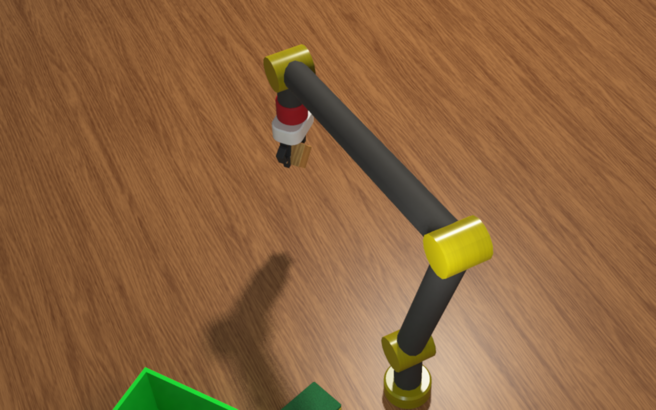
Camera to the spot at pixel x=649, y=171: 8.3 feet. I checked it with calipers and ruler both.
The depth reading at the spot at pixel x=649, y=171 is 8.3 feet.
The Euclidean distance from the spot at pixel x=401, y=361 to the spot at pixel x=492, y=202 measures 2.1 feet.
